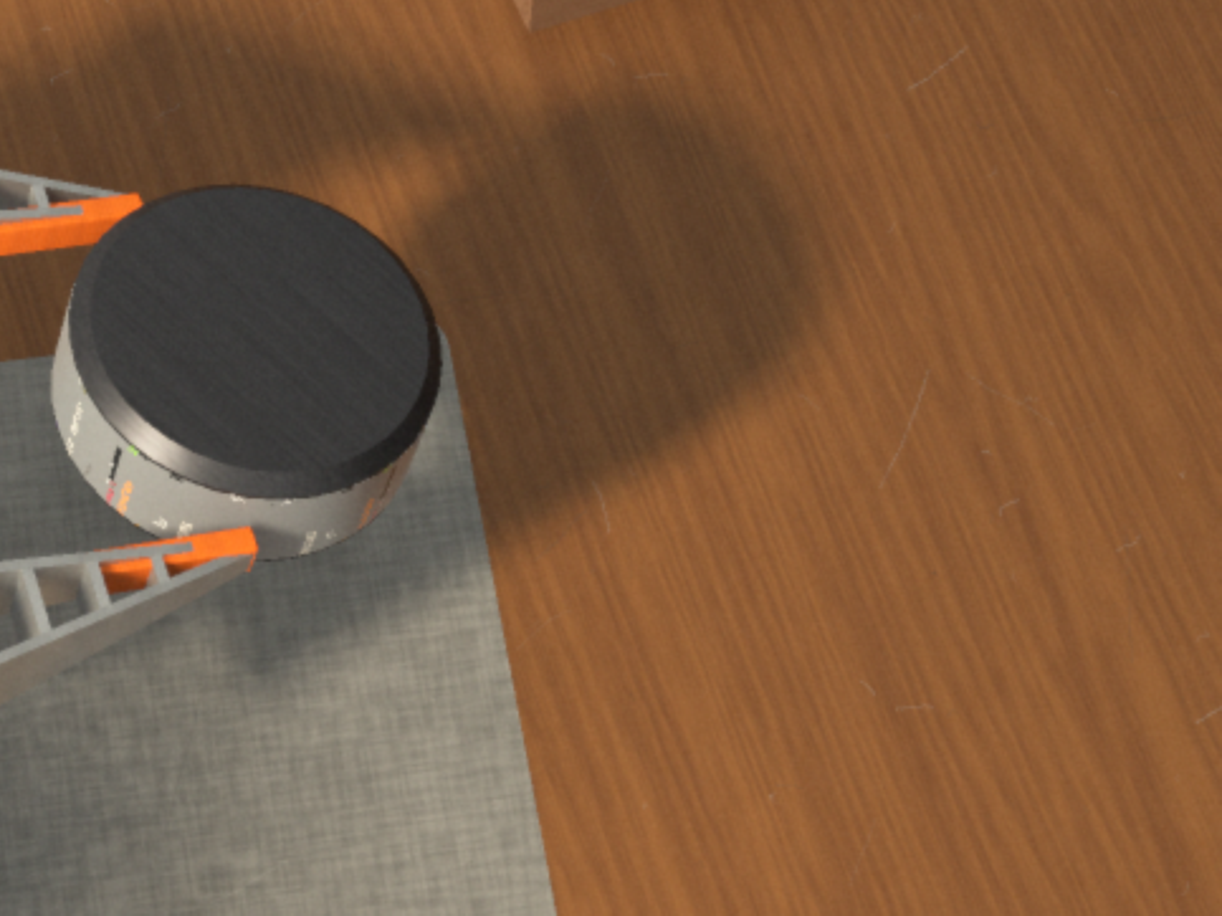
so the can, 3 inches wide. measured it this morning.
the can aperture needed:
3 inches
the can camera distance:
32 inches
